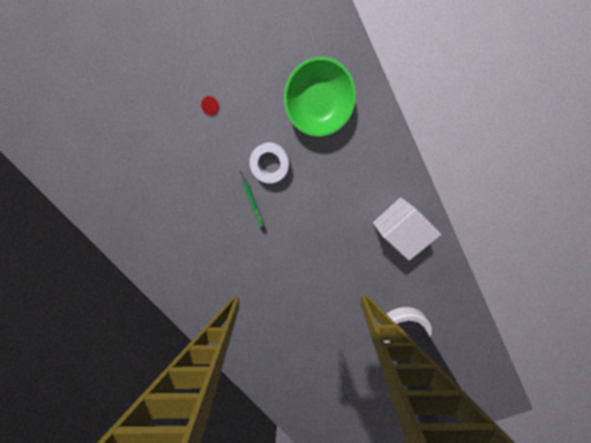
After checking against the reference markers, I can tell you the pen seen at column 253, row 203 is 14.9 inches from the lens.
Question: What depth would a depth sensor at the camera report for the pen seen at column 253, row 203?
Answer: The stated value is 14.9 inches.

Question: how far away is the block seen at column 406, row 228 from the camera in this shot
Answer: Depth: 13.3 inches.

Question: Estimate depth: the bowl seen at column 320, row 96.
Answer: 12.9 inches from the camera.

